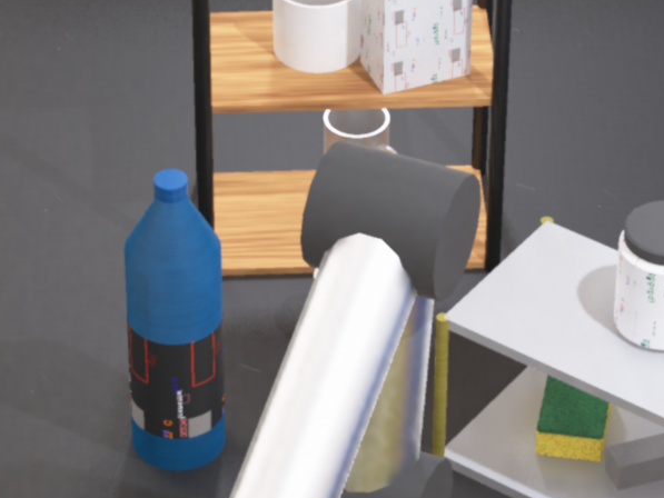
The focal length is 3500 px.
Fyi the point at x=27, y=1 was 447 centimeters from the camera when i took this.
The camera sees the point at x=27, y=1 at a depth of 447 centimeters.
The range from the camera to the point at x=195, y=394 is 372 centimeters.
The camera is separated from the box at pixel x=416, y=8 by 385 centimeters.
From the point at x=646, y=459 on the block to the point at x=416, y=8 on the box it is 56 centimeters.
